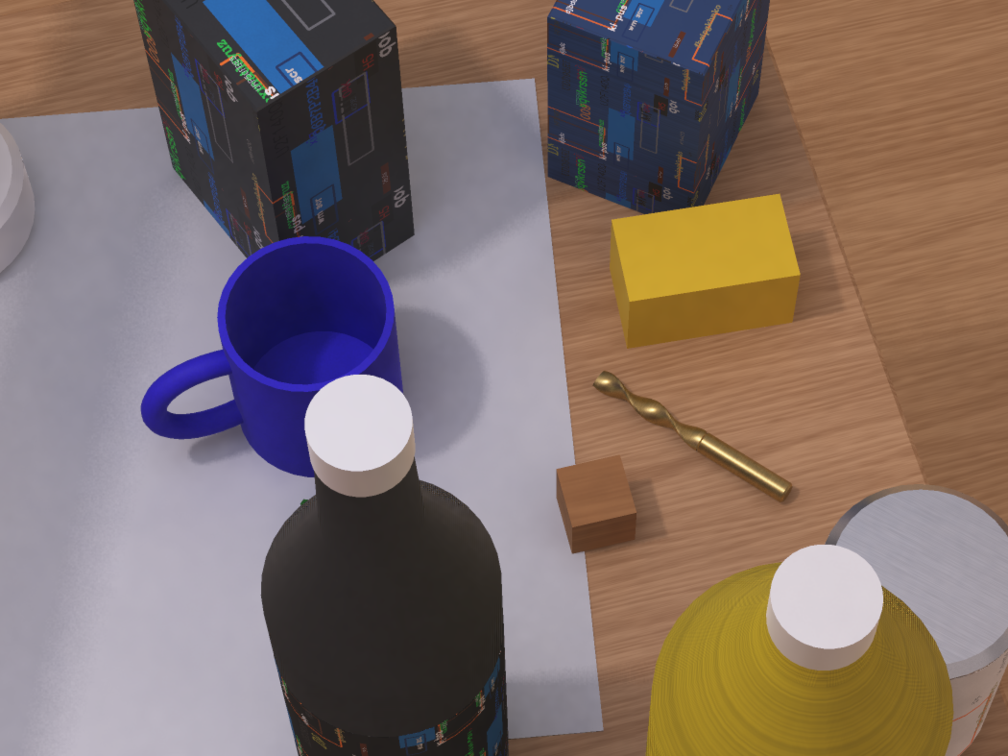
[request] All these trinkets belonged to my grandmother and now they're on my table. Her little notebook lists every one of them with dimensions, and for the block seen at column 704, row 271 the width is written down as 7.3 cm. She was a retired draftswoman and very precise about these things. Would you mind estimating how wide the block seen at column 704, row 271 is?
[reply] 7.3 cm
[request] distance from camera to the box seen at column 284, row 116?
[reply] 99.3 cm
